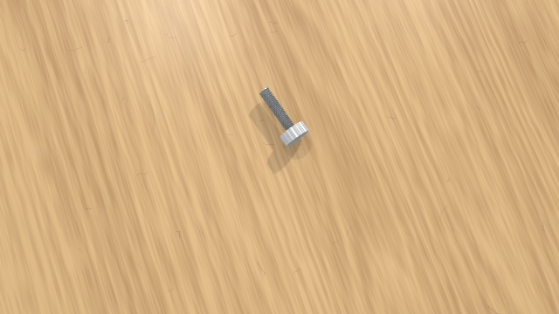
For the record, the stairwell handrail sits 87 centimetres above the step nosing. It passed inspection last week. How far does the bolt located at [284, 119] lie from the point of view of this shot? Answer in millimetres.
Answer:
164
